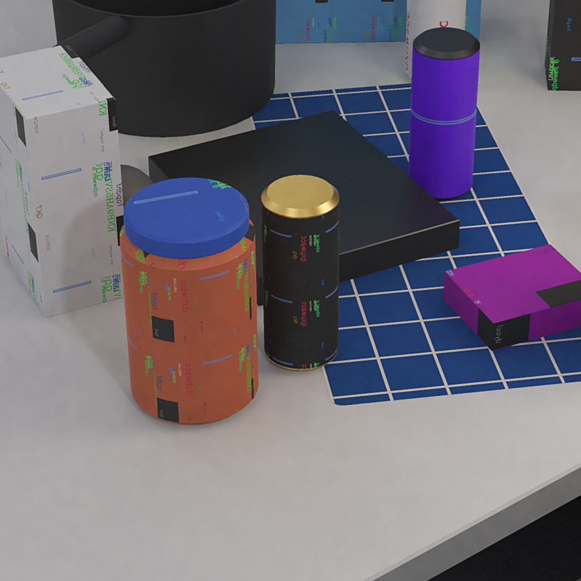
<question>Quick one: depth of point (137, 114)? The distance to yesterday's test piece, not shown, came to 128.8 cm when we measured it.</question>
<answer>About 150.5 cm</answer>
